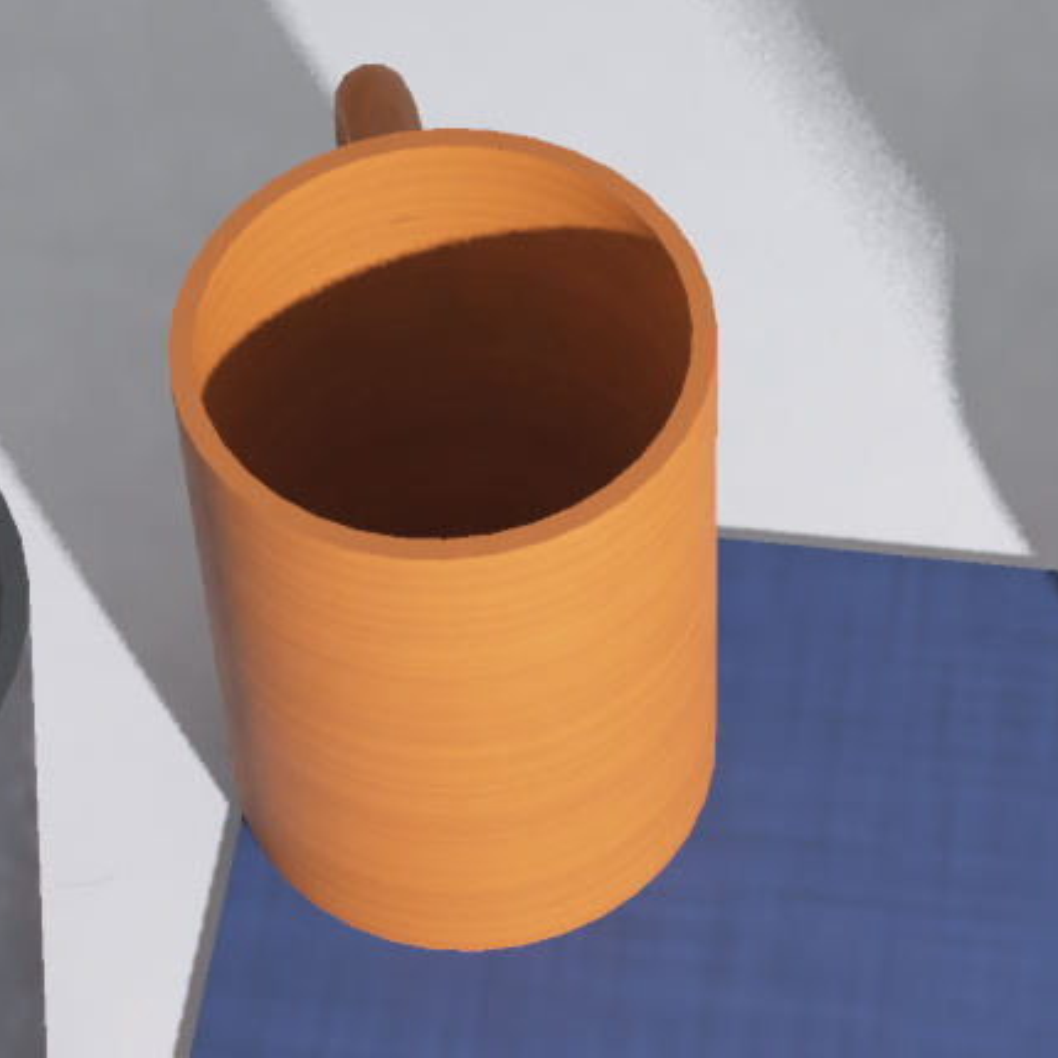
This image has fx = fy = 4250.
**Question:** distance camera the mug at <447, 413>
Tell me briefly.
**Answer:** Depth: 0.578 m.

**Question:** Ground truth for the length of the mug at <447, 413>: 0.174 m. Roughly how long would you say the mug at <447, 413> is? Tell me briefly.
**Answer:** It's 0.174 m.

